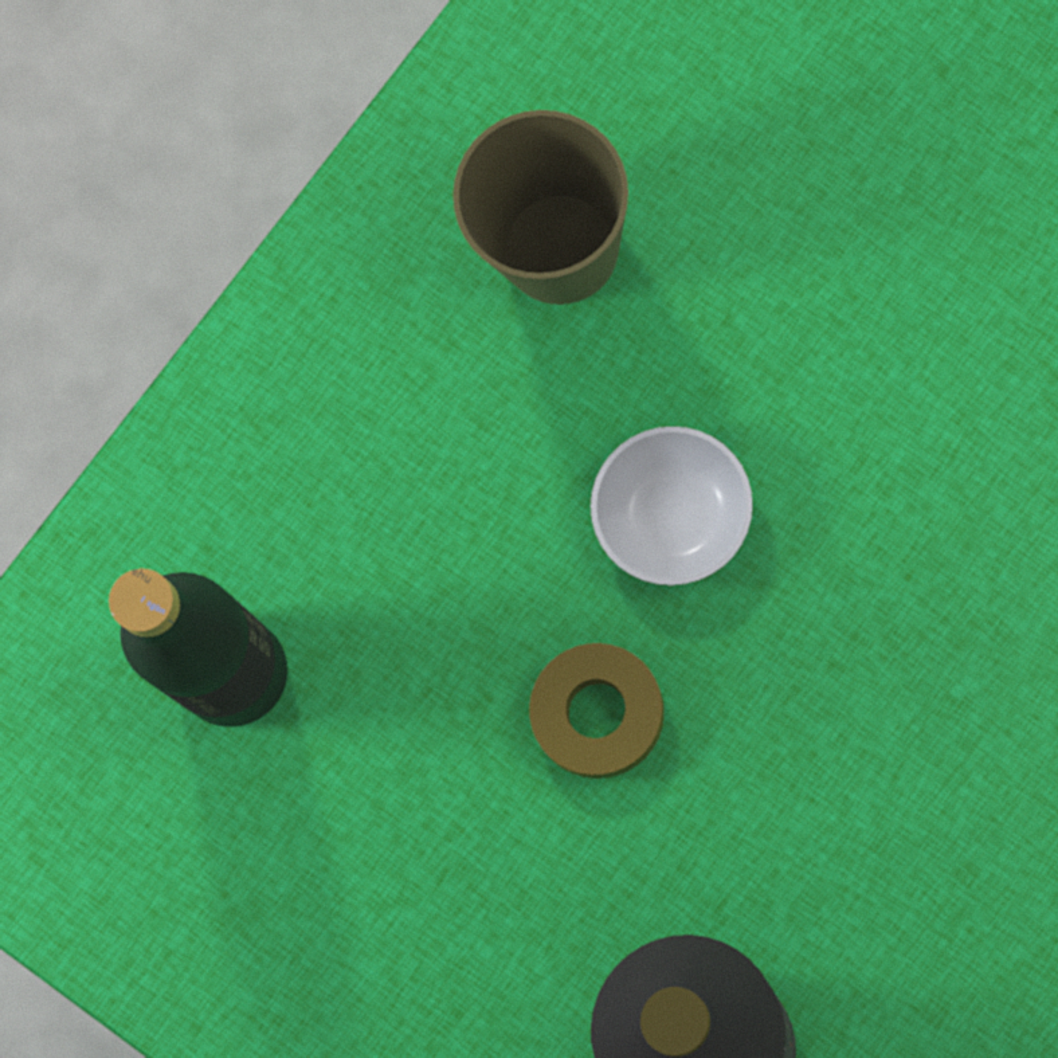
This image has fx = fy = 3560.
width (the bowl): 0.09 m
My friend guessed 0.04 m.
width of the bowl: 0.09 m
